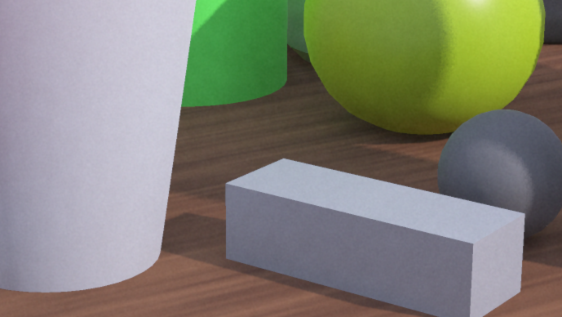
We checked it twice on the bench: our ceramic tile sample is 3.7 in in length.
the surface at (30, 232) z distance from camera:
16.3 in
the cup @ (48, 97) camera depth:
15.6 in
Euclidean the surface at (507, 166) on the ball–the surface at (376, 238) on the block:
1.8 in
